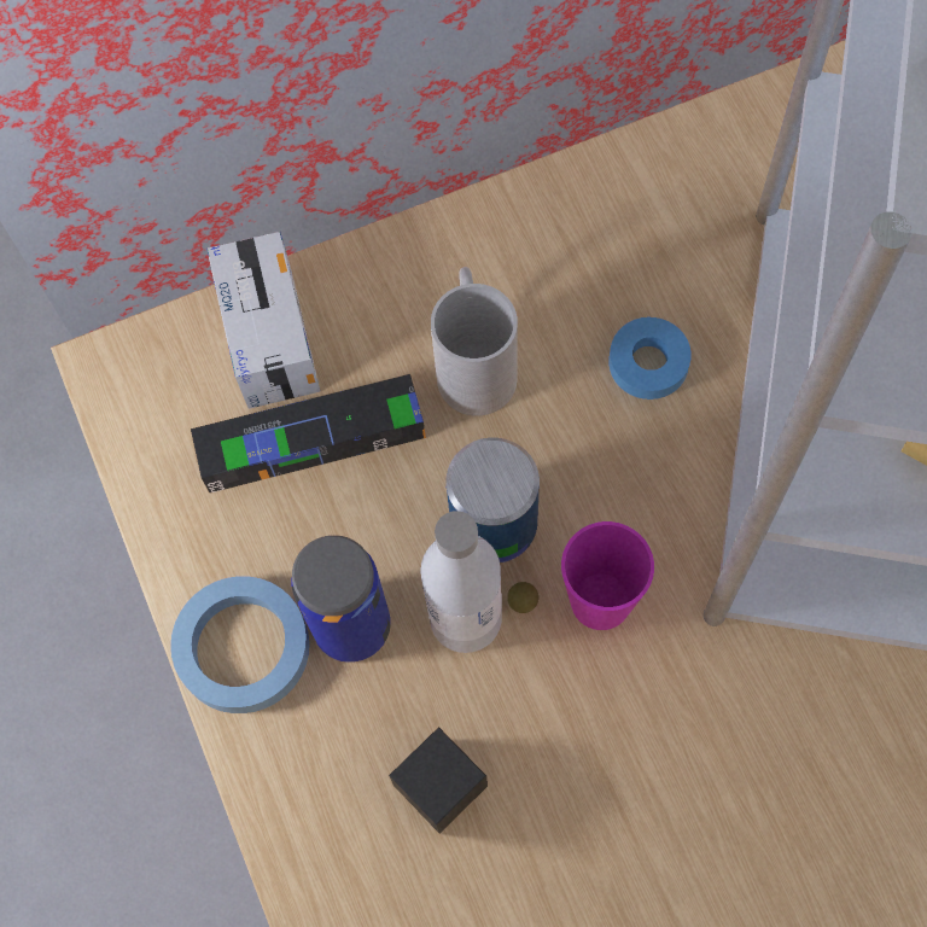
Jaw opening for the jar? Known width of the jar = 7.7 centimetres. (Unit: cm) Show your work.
True size ~ 7.7 cm, as given
There's nothing to calculate: the width is 7.7 cm.
